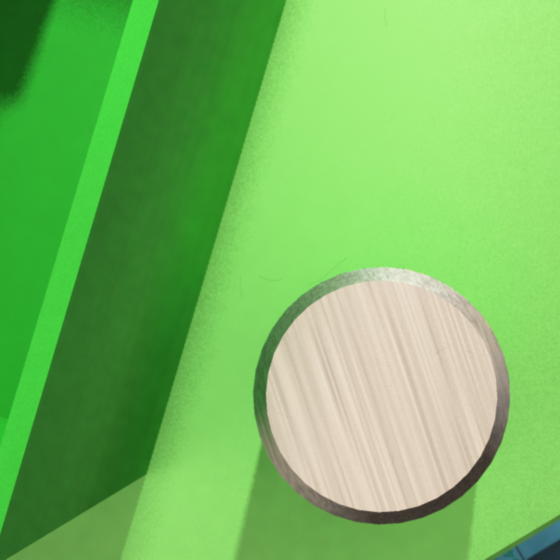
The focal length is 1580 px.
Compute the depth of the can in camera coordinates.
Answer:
about 45.1 cm
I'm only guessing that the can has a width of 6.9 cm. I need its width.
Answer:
about 7.3 cm
